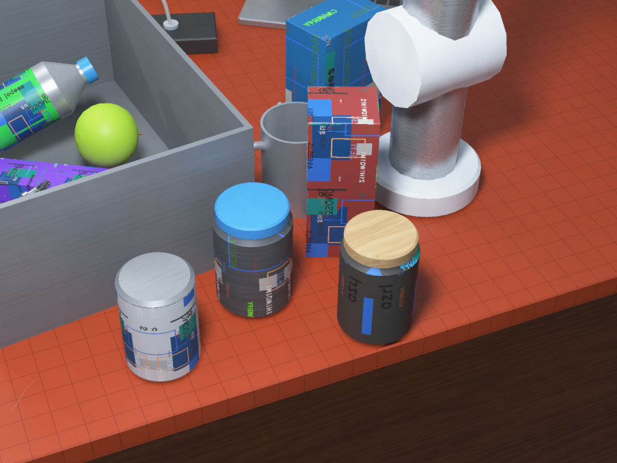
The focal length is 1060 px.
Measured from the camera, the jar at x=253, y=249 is 102.7 centimeters away.
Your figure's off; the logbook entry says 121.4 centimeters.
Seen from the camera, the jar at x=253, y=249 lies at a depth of 121.4 centimeters.
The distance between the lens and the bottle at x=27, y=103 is 141.9 centimeters.
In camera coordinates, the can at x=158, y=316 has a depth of 114.2 centimeters.
